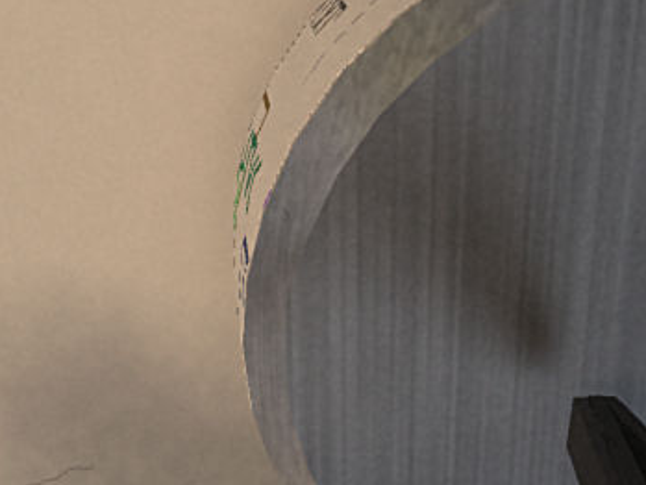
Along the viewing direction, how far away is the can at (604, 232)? ~10.9 cm.
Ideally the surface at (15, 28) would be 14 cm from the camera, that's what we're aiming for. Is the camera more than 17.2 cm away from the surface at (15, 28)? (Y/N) N.
